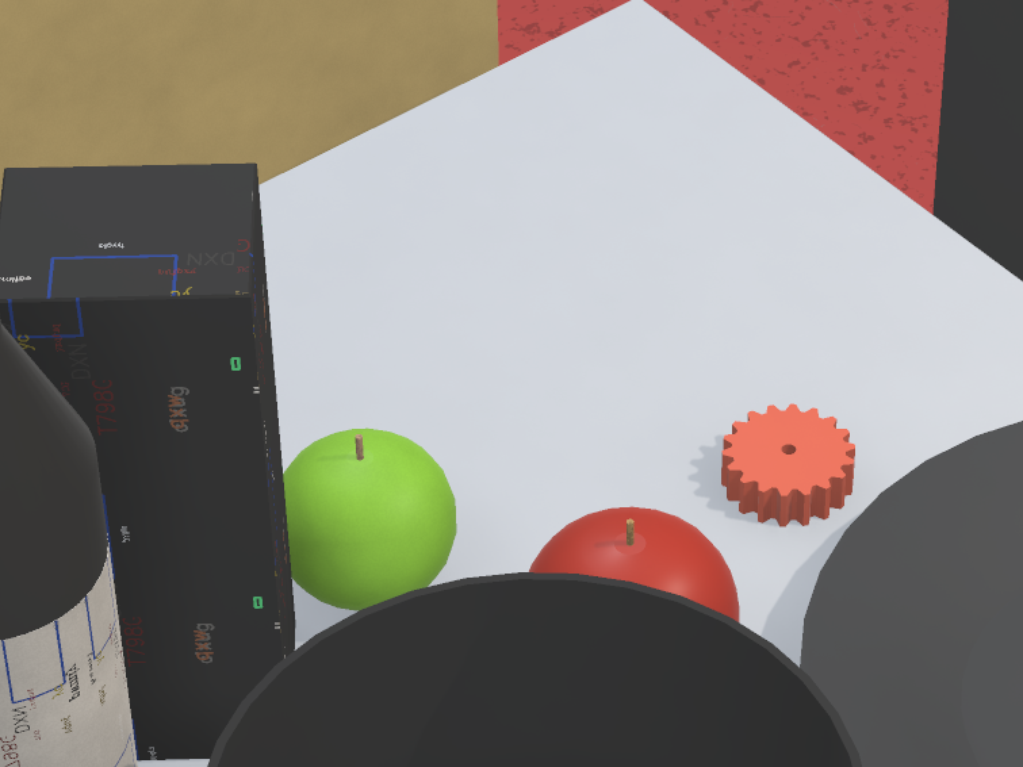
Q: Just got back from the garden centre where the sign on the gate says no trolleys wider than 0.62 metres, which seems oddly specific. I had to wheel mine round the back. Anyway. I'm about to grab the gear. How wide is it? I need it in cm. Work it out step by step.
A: Depth ≈ 140.5 cm
Opposite edges: (721, 466), (853, 466)
Size in pixels = 853 - 721 = 132 px
Focal length ≈ 3900 px
Real size = depth × size in pixels / focal length = 140.5 × 132 / 3900 = 4.8 cm
